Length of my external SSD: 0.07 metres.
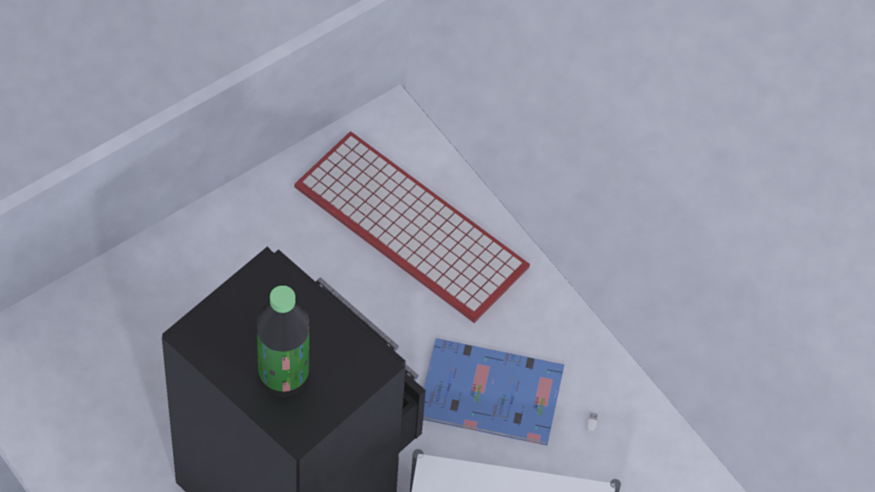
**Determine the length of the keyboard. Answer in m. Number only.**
0.36

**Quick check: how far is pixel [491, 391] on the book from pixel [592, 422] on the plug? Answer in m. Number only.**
0.15

